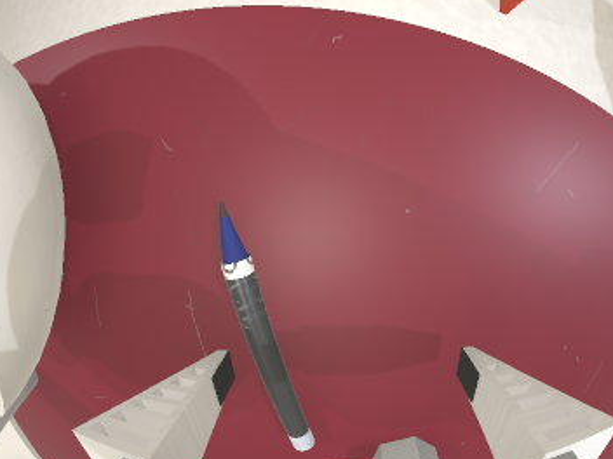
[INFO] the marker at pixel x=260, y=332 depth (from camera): 12.1cm.
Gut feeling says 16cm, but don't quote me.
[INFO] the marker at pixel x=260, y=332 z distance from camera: 12.1cm.
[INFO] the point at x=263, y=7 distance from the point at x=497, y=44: 113.4cm.
